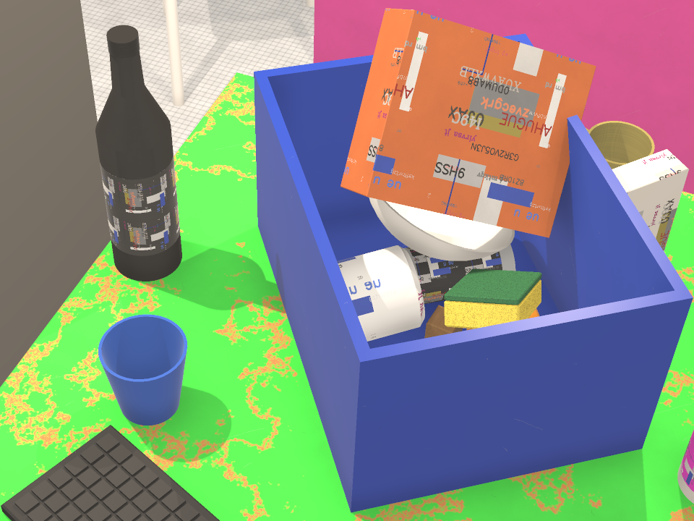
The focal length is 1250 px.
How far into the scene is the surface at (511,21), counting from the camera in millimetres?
1796 mm
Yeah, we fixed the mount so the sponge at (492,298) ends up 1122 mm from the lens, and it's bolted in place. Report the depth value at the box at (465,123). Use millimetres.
1174 mm
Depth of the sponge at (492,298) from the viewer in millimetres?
1122 mm
